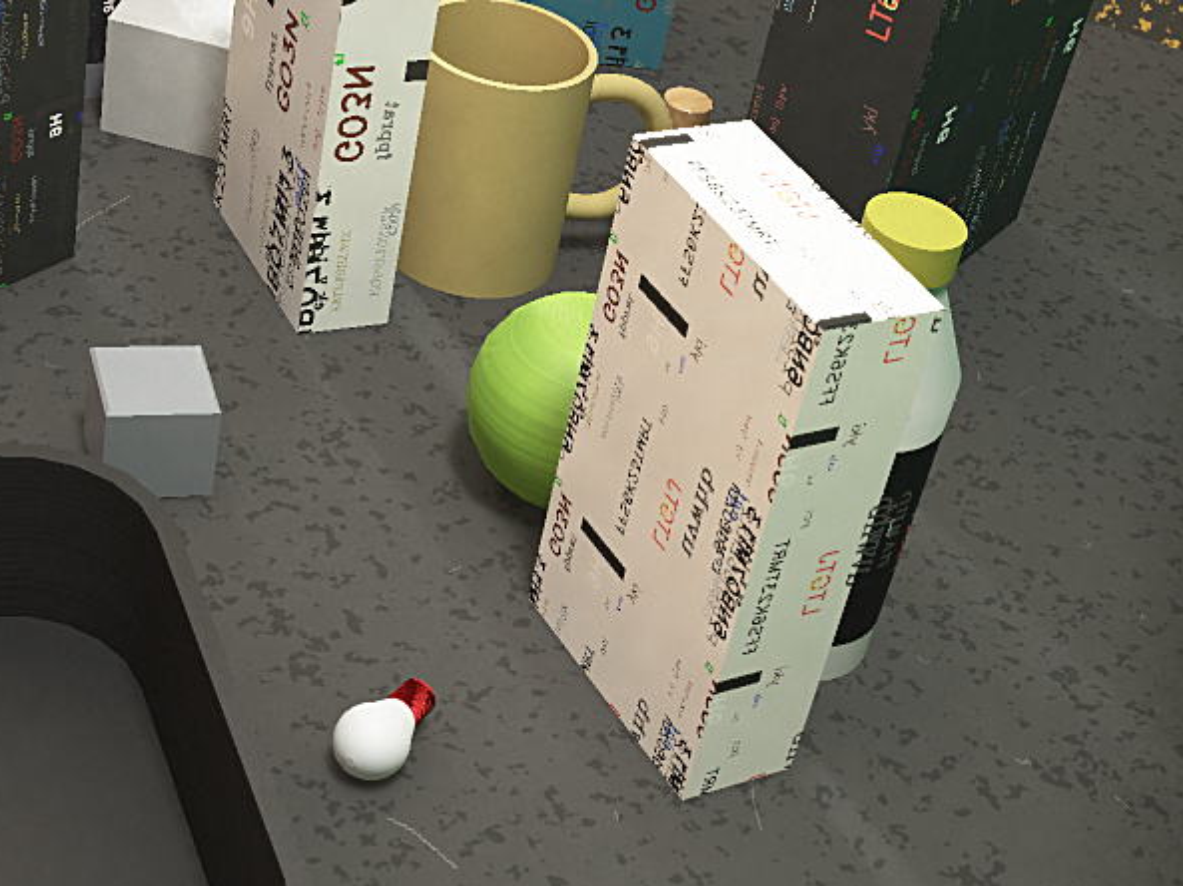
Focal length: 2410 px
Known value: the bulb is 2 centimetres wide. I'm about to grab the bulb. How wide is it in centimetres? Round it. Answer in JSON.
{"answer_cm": 2}
